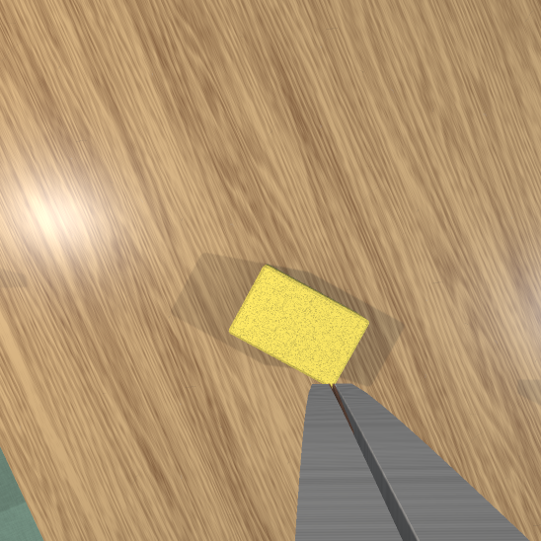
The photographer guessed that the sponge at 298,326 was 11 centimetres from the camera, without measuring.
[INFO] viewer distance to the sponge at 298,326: 26 centimetres
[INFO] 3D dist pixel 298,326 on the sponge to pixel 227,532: 20 centimetres
